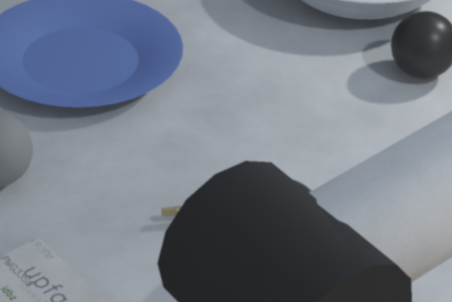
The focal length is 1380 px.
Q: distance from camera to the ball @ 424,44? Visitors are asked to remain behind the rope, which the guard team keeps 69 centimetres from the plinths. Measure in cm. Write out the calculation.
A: Real span: about 5.5 cm
Endpoints: (401, 68), (448, 20)
Span in the image = sqrt((448 - 401)^2 + (68 - 20)^2) = 67 px
Depth = focal length * real span / span in the image = 1380 * 5.5 / 67 = 113.3 cm
